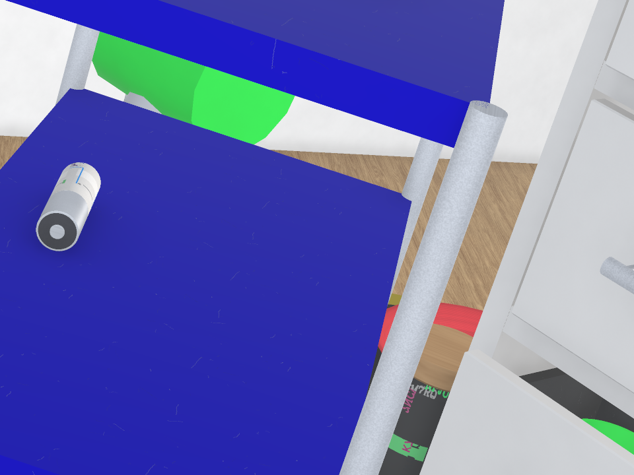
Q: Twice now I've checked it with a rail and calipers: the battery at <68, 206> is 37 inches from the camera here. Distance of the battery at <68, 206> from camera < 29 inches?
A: No.
